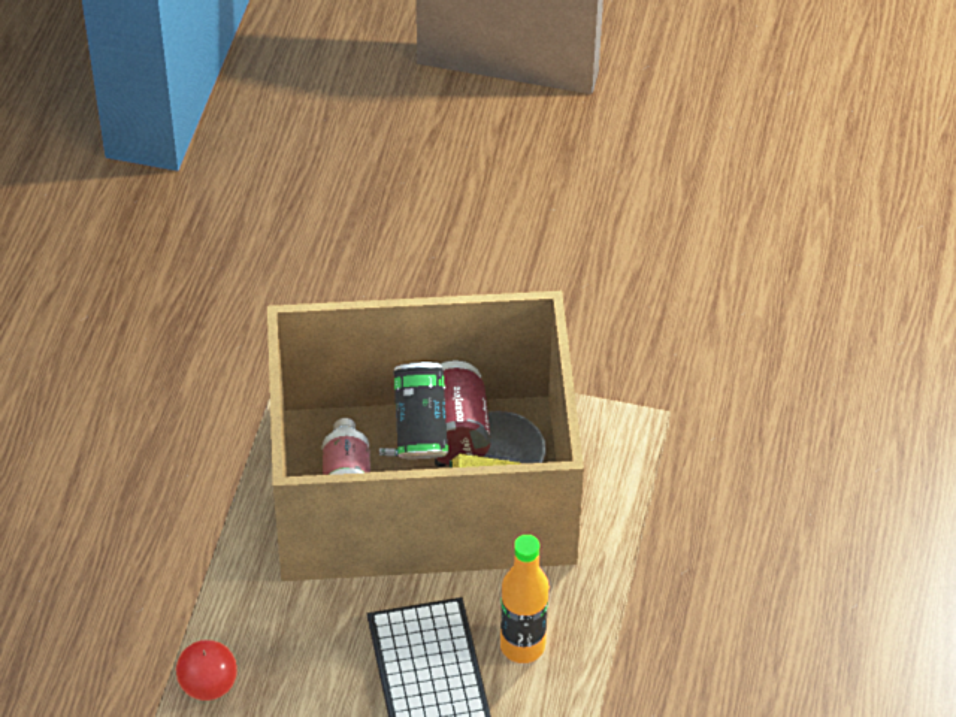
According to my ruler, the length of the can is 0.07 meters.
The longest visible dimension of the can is 0.07 meters.
